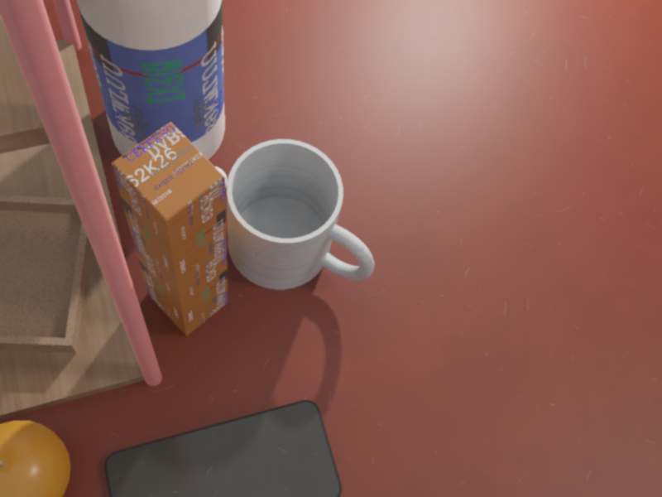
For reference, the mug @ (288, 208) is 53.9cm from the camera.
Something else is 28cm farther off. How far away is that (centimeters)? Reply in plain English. It works out to 81.9cm.
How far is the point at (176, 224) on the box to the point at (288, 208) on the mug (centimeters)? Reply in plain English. It comes to 18.3cm.
